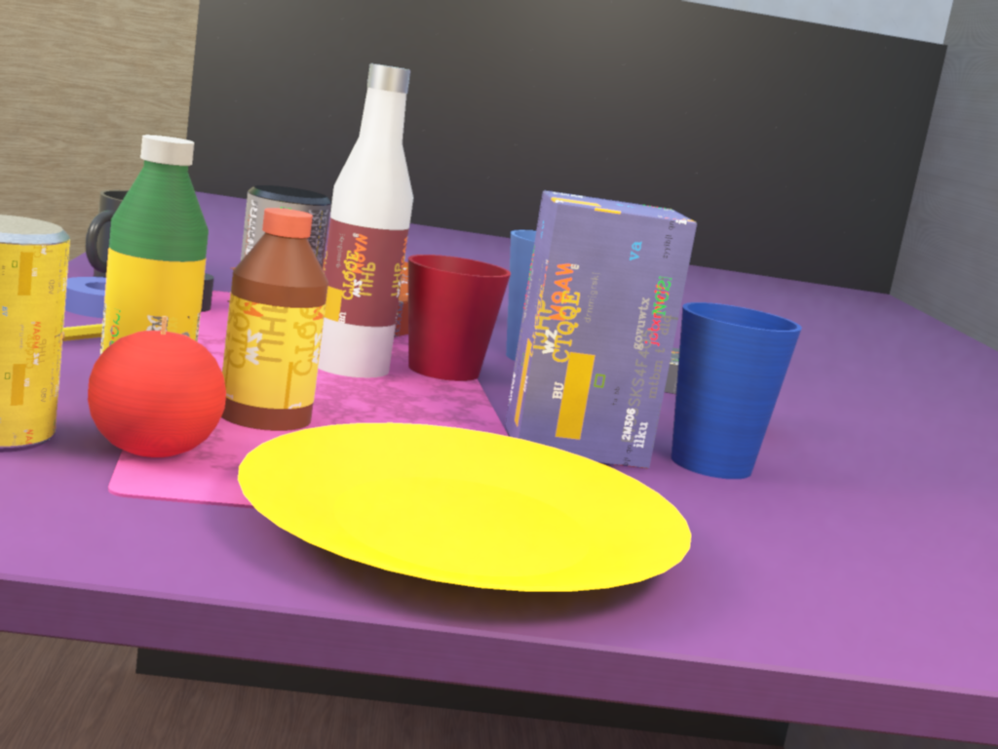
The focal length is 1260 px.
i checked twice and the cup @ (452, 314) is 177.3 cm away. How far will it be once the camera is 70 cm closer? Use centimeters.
107.3 cm
